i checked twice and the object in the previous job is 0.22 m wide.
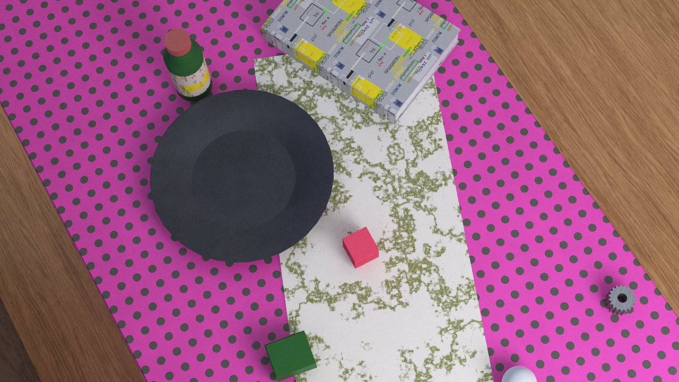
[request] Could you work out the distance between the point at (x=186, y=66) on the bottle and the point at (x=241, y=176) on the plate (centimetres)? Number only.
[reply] 15.2
